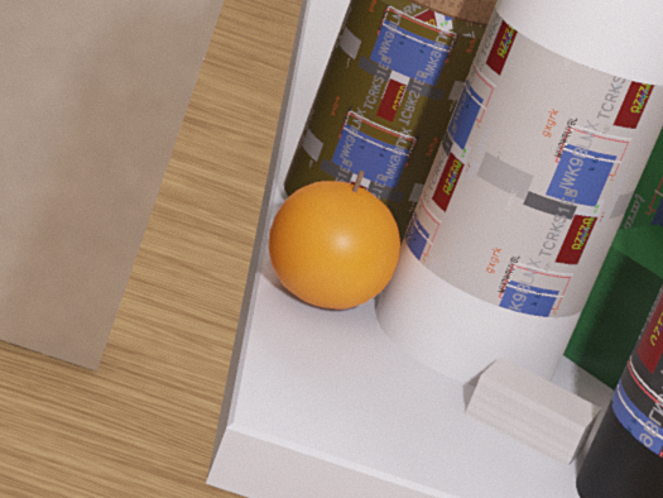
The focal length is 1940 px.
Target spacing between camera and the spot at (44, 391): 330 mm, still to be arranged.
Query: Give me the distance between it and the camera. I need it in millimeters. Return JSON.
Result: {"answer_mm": 2303}
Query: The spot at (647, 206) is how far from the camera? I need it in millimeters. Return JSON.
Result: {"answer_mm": 967}
